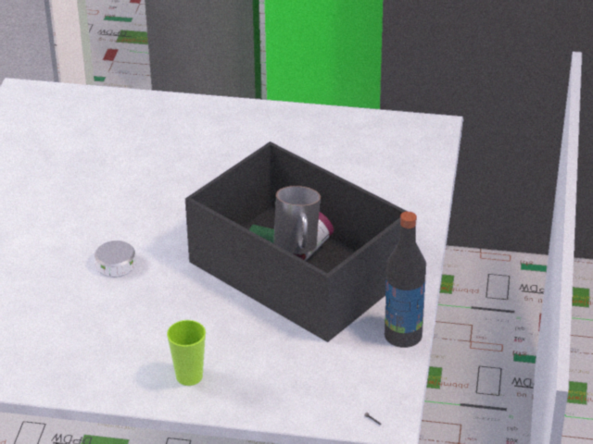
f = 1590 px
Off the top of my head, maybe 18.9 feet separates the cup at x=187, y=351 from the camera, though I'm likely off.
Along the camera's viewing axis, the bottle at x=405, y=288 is 9.9 feet out.
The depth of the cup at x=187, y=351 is 9.7 feet.
